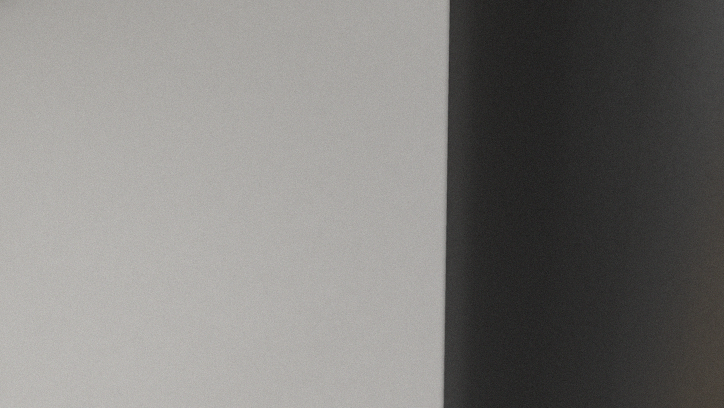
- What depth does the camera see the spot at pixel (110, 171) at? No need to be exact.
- The spot at pixel (110, 171) has a depth from the camera of 95 in.
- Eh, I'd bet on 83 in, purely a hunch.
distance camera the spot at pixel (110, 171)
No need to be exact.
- The spot at pixel (110, 171) sits 95 in from the camera.
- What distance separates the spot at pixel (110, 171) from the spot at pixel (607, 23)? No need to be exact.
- The vector from the spot at pixel (110, 171) to the spot at pixel (607, 23) has a length of 91 in.
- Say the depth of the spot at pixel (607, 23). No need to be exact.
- In camera coordinates, the spot at pixel (607, 23) has a depth of 7 in.
